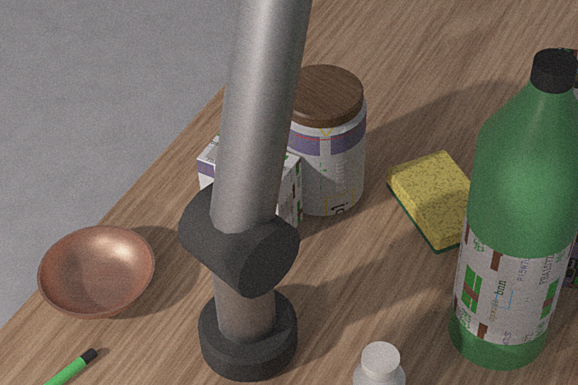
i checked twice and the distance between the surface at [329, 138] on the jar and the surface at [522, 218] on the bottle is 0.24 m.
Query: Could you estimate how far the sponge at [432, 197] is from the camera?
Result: 0.935 m.
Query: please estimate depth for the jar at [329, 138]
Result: 0.873 m.
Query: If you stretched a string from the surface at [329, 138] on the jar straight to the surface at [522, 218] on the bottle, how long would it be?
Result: 0.24 m.
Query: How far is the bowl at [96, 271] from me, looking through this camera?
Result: 0.911 m.
